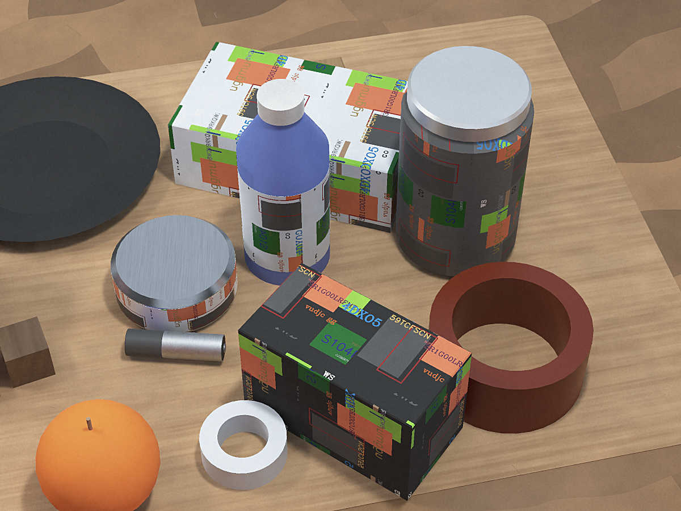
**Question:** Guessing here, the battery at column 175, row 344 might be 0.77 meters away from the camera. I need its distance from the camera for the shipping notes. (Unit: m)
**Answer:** around 0.89 meters

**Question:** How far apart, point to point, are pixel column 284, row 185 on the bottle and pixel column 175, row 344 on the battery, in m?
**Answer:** around 0.13 meters

